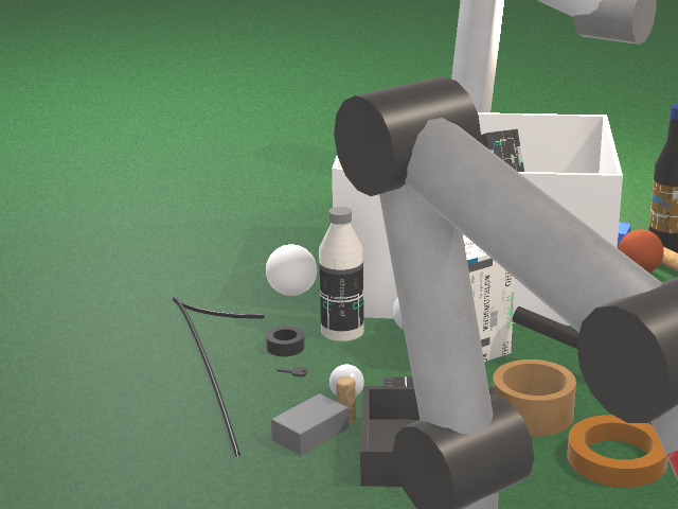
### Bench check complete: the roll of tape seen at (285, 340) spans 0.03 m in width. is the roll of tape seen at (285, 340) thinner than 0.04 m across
yep

